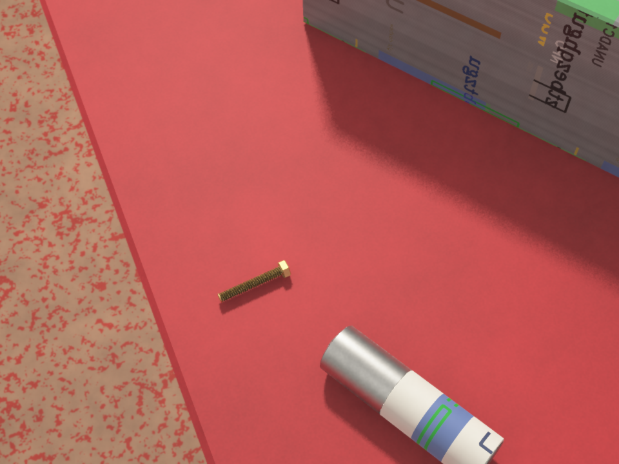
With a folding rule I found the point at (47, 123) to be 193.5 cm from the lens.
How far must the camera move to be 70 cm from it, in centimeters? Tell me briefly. That comes to 123.5 cm.
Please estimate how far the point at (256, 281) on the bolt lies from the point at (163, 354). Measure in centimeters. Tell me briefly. 135.2 cm
